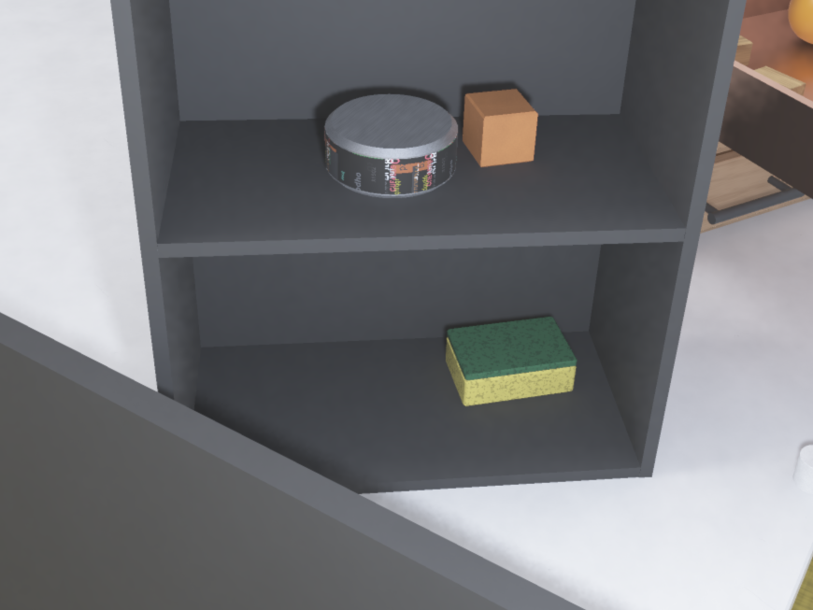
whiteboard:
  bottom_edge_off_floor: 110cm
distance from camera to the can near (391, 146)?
66cm
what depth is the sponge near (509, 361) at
80.8cm
